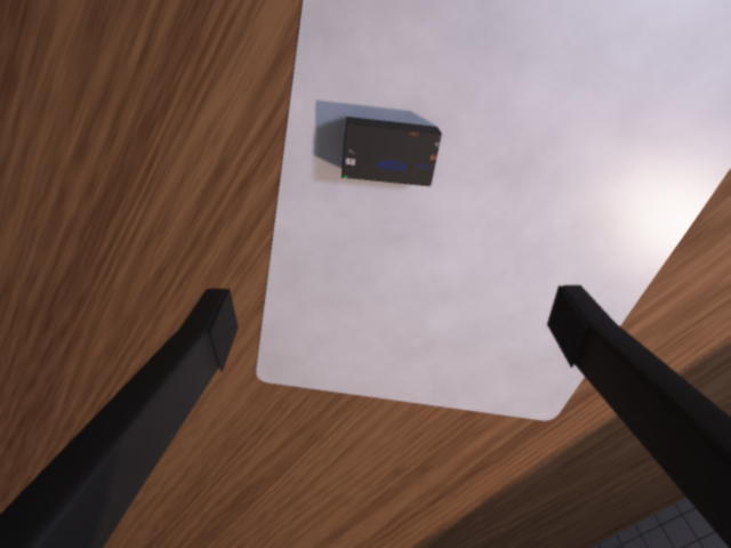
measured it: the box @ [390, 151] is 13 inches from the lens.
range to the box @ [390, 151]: 13 inches.
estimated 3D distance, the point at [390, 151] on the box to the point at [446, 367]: 10 inches.
